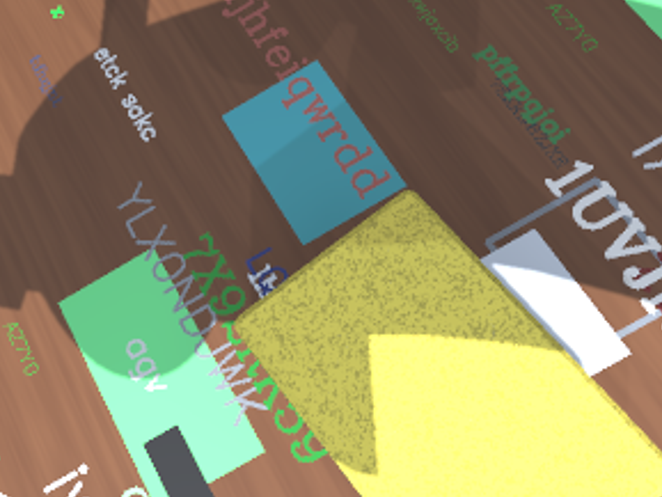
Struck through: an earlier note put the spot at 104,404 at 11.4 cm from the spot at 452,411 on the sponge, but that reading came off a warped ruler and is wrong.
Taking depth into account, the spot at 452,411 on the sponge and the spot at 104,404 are 10.6 cm apart.
